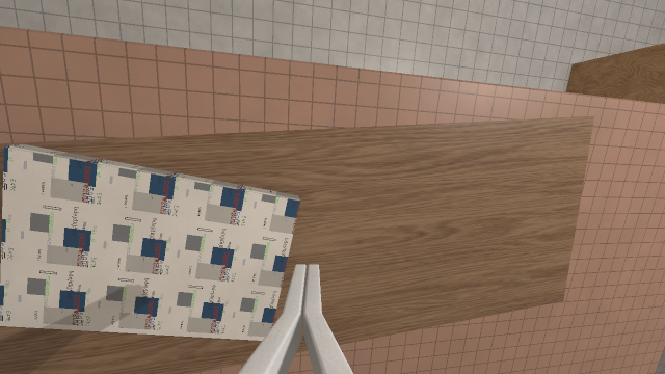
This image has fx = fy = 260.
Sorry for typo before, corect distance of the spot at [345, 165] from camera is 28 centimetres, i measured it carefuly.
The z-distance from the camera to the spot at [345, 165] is 28 centimetres.
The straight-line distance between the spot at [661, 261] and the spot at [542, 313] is 22.1 centimetres.
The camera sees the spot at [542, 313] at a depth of 38.4 centimetres.
